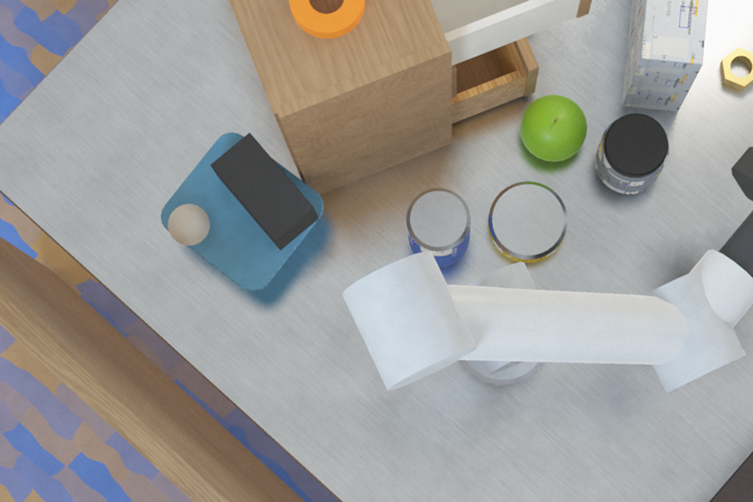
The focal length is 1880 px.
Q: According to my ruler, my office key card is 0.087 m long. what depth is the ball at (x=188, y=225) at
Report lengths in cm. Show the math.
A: Physical size ≈ 4.1 cm
Endpoints: (174, 239), (203, 210)
Size in the image = sqrt((203 - 174)^2 + (239 - 210)^2) = 41 px
Depth = focal length * physical size / size in the image = 1880 * 4.1 / 41 = 188.0 cm
